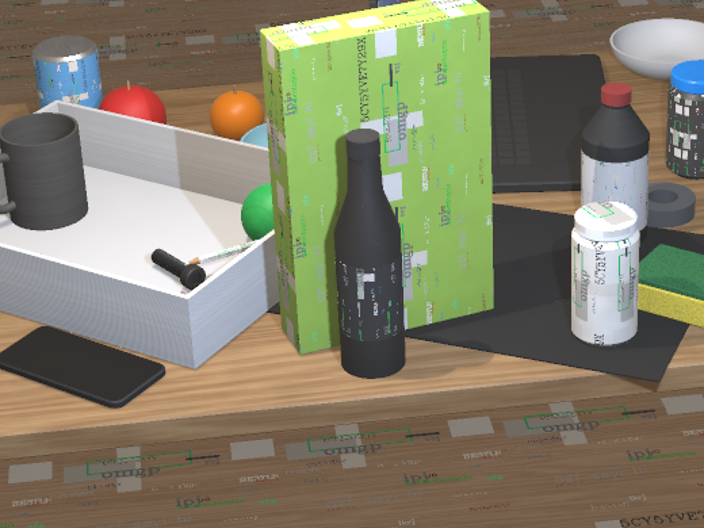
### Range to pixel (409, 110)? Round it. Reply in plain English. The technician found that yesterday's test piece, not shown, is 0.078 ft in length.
6 ft from the camera.

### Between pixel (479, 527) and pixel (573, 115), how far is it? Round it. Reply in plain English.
I get 3 ft.

